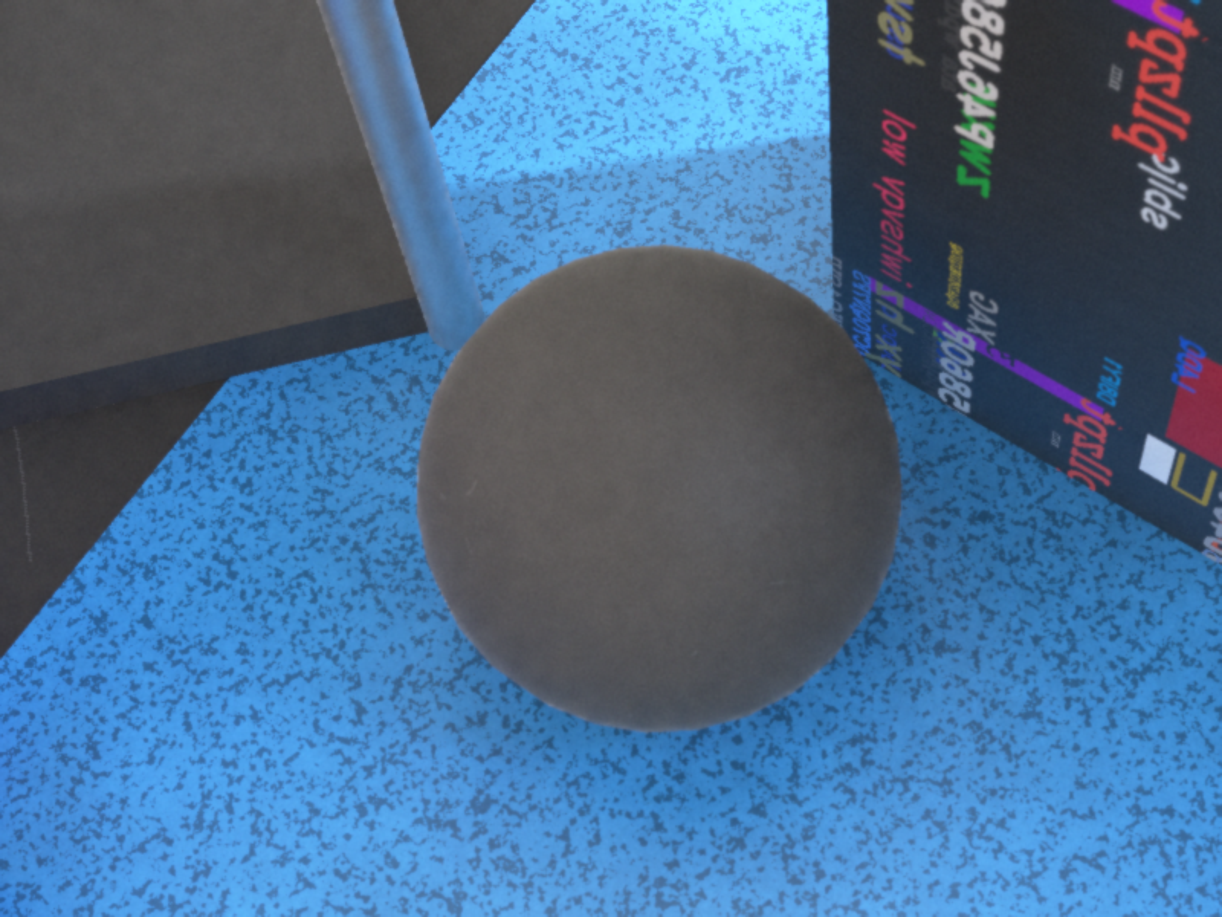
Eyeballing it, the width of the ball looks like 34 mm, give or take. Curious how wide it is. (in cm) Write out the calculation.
Distance from the camera ≈ 29.0 cm
Edges: (461, 349), (857, 626)
Size in the image = √((857 − 461)² + (626 − 349)²) = 483 px
Focal length ≈ 2180 px
True size = distance from the camera × size in the image ÷ focal length = 29.0 × 483 ÷ 2180 = 6.4 cm
